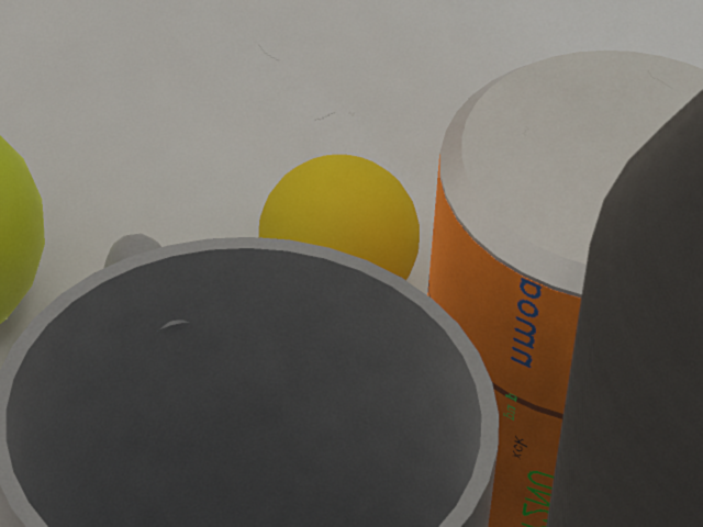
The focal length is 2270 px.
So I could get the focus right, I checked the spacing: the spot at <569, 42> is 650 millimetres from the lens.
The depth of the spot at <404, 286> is 419 millimetres.
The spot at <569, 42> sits 650 millimetres from the camera.
